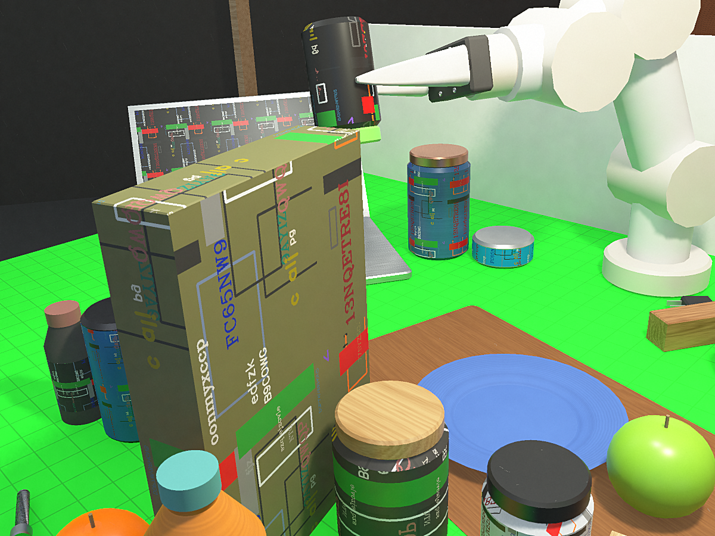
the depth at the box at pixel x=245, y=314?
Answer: 40.8 cm
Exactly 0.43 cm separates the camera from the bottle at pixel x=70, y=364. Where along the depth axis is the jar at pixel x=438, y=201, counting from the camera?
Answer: 95.6 cm
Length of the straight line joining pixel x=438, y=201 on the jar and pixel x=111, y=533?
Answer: 63.3 cm
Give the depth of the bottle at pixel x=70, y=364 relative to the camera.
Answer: Roughly 64.1 cm. The 0.43 cm figure must have the wrong number or unit.
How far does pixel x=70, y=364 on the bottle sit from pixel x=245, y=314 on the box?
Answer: 31.1 cm
